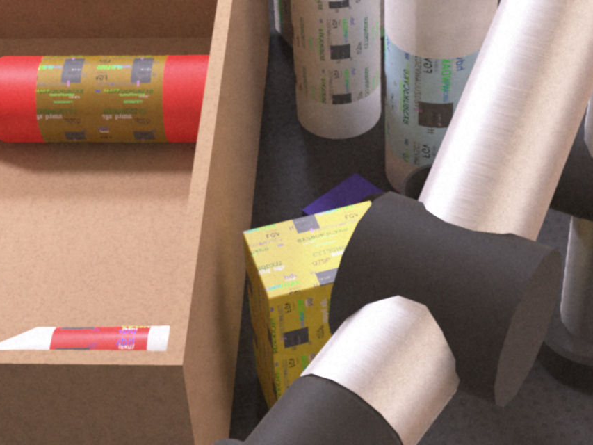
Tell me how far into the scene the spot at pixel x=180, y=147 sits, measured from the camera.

roughly 1312 millimeters

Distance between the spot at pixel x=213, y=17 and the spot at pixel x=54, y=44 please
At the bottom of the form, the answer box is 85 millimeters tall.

roughly 158 millimeters

